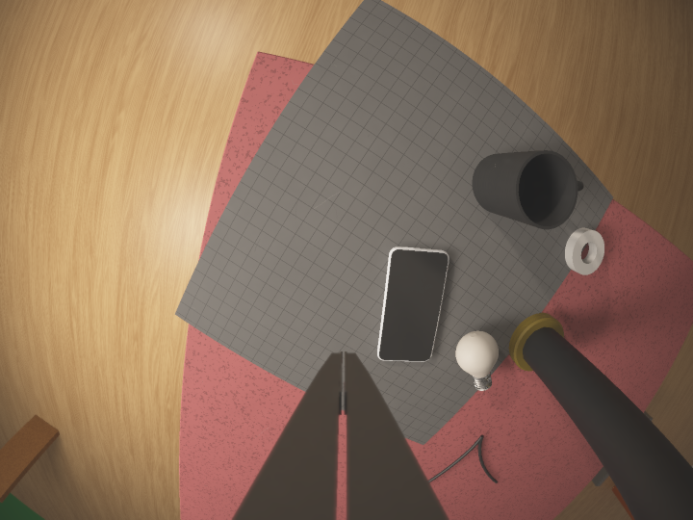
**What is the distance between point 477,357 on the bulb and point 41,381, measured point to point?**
89.6 in

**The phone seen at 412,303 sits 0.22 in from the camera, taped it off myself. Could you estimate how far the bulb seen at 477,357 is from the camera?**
15 in

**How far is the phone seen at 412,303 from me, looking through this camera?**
Roughly 16.2 in. The 0.22 in figure must have the wrong number or unit.

